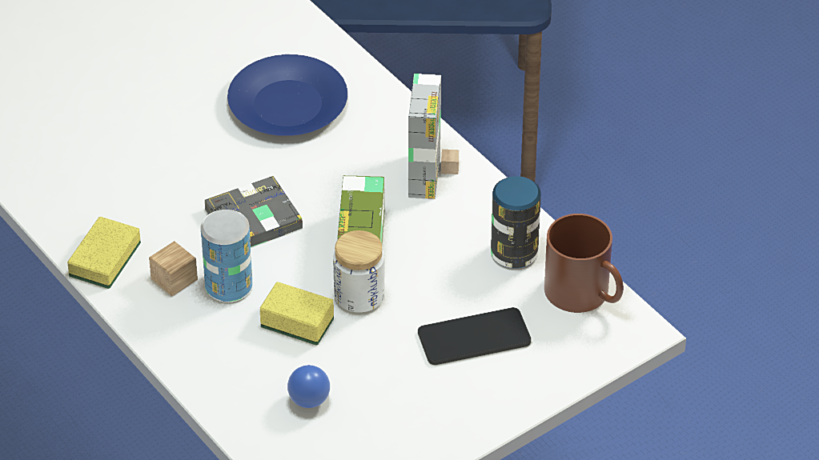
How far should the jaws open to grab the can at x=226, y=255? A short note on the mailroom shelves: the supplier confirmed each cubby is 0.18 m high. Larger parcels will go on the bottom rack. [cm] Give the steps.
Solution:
Distance from the camera ≈ 361.2 cm
Endpoints: (203, 257), (251, 254)
Size in pixels = √((251 - 203)² + (257 - 254)²) = 48 px
Focal length ≈ 2670 px
Physical size = distance from the camera × size in pixels / focal length = 361.2 × 48 / 2670 = 6.5 cm
